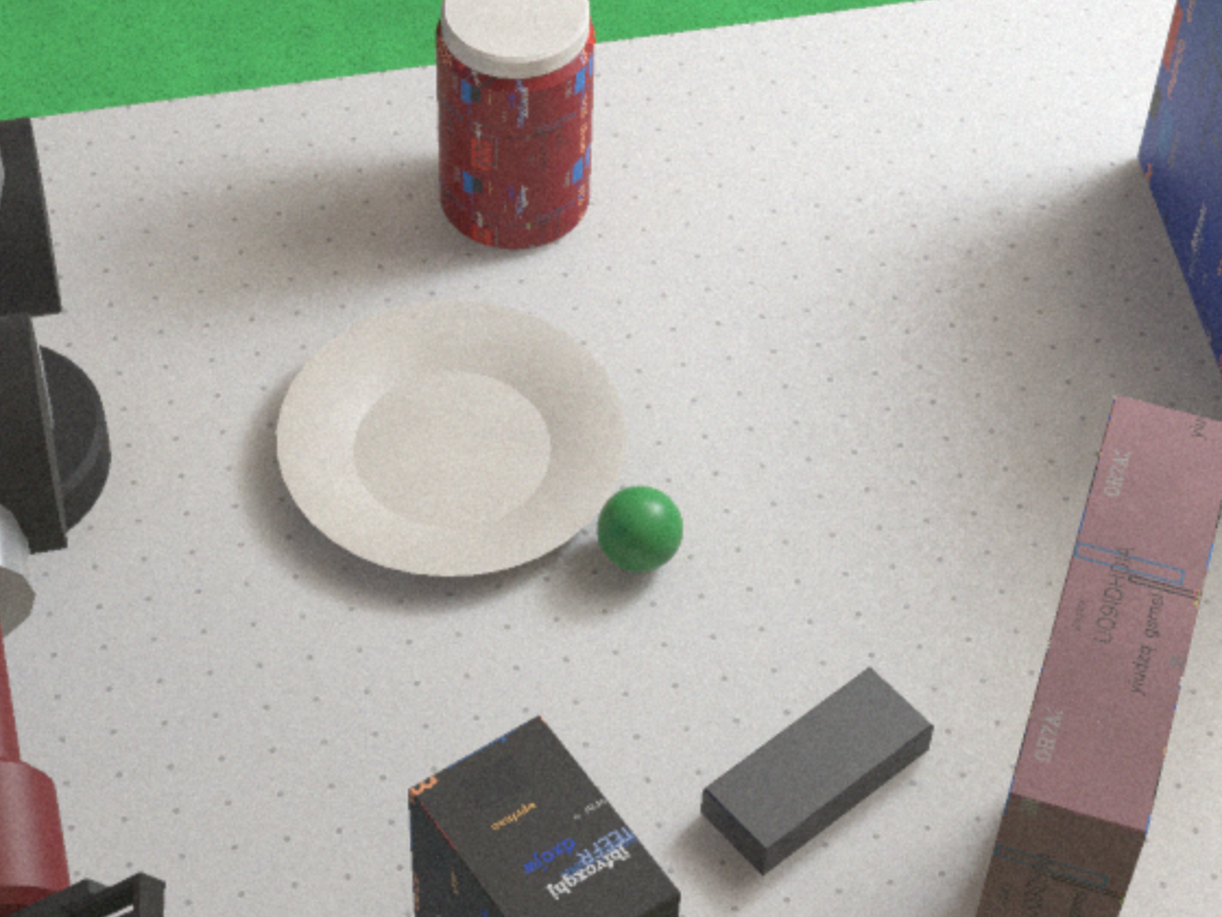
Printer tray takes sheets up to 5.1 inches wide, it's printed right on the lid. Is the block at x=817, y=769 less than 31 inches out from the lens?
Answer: Nope
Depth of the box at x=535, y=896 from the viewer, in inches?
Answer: Somewhere near 42.9 inches.
